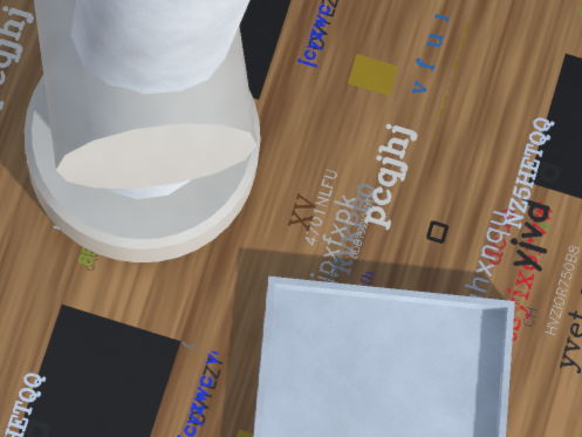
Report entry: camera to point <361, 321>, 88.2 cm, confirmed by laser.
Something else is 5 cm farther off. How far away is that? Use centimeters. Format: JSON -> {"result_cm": 93.2}
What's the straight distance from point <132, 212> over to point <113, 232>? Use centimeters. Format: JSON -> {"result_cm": 1.1}
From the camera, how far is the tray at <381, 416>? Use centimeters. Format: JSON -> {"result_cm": 87.2}
